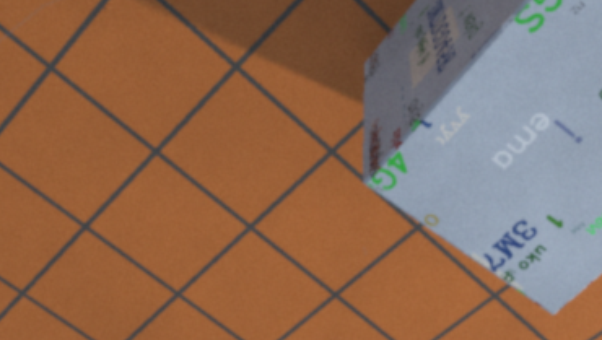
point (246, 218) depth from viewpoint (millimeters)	310
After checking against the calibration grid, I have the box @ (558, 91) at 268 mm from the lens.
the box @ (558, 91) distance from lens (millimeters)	268
